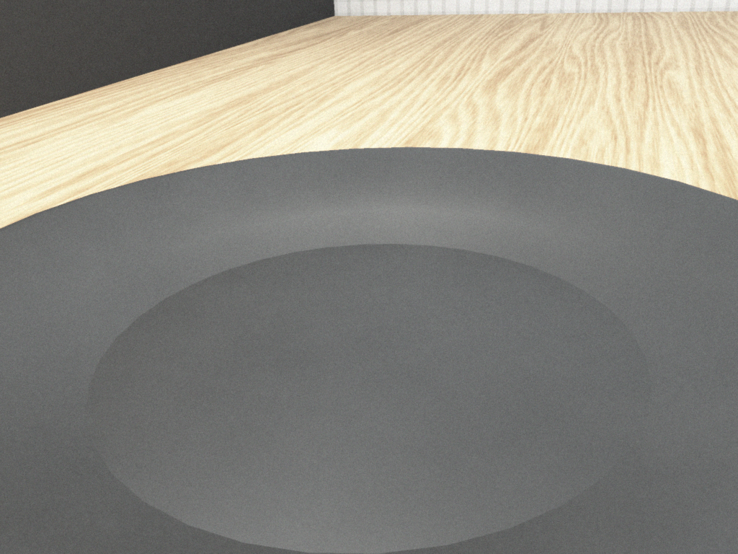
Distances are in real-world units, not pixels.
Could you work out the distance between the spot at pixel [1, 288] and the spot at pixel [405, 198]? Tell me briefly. Straight line: 0.14 m.
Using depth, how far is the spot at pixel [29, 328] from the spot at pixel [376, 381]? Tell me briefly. Somewhere around 0.096 m.
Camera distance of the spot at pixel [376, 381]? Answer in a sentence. The camera is 0.175 m from the spot at pixel [376, 381].
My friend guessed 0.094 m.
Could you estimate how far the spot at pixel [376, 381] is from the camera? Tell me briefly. Estimated at 0.175 m.
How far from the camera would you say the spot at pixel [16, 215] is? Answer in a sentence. It's 0.311 m away.
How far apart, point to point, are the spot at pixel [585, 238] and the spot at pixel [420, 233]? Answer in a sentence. I get 0.057 m.
